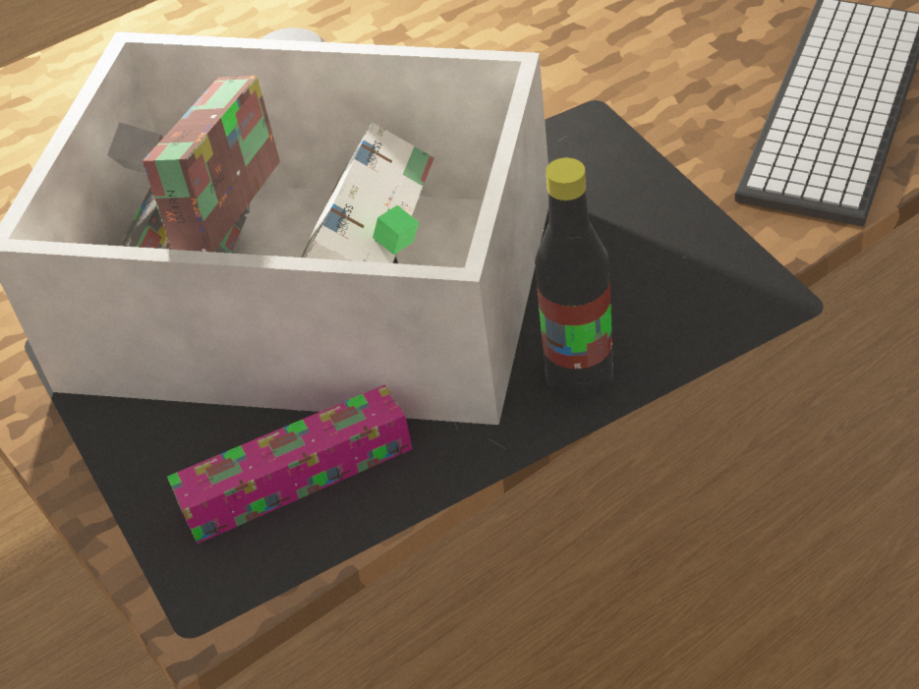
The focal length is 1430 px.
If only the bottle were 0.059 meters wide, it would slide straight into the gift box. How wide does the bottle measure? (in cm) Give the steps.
Distance ≈ 115.0 cm
Edges: (537, 281), (608, 276)
Size in the image = sqrt((608 - 537)^2 + (281 - 276)^2) = 71 px
True size = distance * size in the image / focal length = 115.0 * 71 / 1430 = 5.7 cm
